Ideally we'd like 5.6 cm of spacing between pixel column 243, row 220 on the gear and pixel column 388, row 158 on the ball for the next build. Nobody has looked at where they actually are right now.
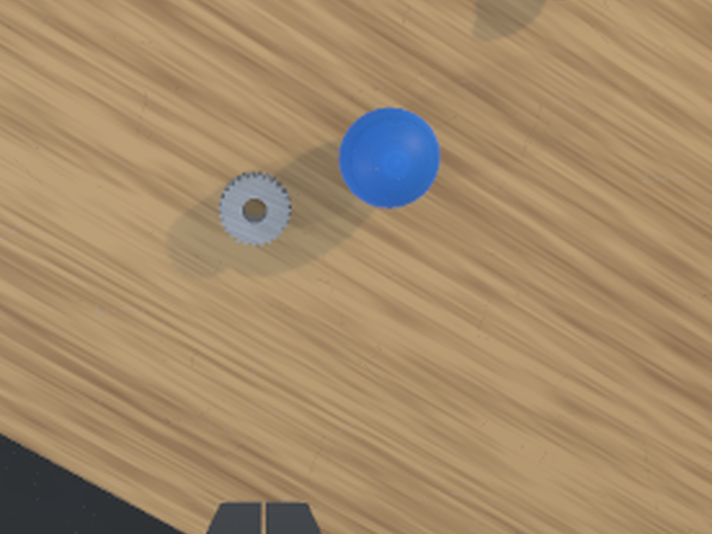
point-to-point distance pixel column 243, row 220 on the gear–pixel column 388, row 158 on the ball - 7.1 cm
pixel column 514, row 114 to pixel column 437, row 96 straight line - 3.6 cm
